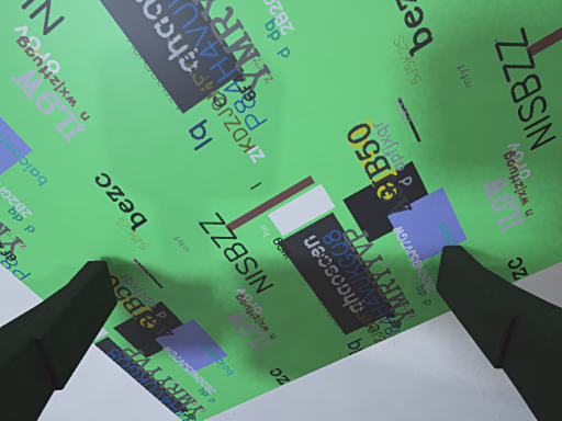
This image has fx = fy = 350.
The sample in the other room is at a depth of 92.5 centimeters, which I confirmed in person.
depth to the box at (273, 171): 9.4 centimeters
